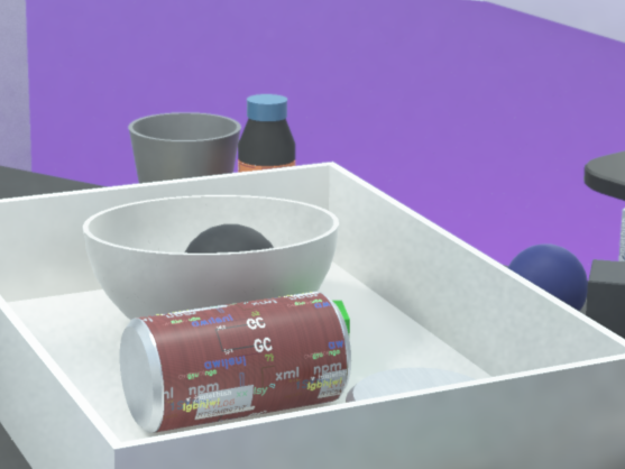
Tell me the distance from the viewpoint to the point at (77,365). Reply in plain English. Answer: That's 43.8 in.
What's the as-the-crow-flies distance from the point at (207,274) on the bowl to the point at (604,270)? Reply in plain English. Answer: They're about 9.3 in apart.
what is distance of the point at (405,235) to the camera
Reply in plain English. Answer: The camera is 46.8 in from the point at (405,235).
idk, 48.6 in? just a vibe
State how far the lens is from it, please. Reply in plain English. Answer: It's 46.8 in away.
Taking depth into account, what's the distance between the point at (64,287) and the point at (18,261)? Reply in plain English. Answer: 1.5 in or so.
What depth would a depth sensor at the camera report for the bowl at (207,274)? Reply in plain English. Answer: Its depth is about 42.2 in.
